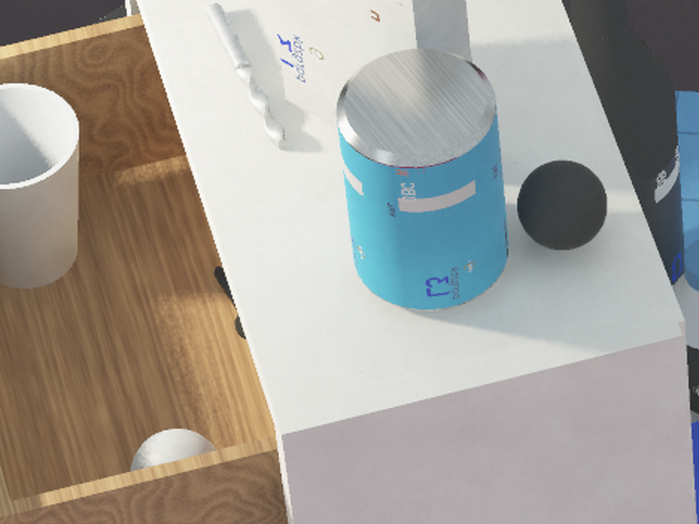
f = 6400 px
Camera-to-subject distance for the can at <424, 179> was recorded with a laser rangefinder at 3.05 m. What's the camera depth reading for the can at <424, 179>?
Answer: It's 3.05 m, as stated.
